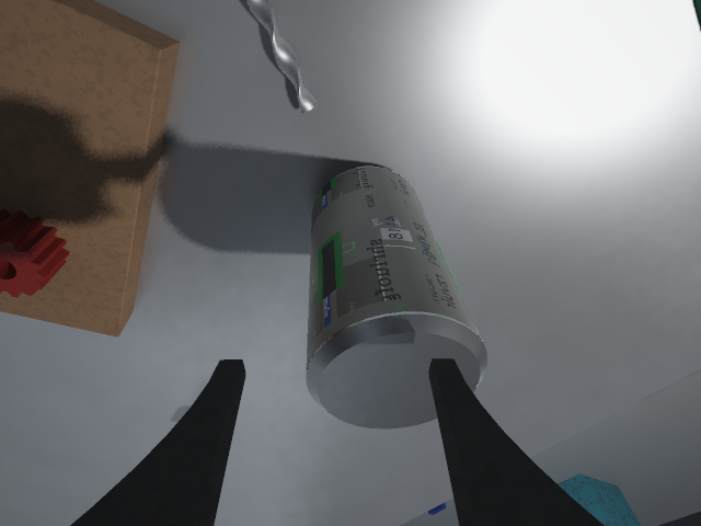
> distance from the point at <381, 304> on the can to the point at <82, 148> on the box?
approximately 16 centimeters
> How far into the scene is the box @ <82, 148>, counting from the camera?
approximately 17 centimeters
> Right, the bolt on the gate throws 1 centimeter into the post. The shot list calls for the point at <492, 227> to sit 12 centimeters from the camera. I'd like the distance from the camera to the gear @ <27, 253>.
approximately 17 centimeters
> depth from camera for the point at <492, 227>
approximately 24 centimeters
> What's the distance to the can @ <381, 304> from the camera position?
approximately 12 centimeters
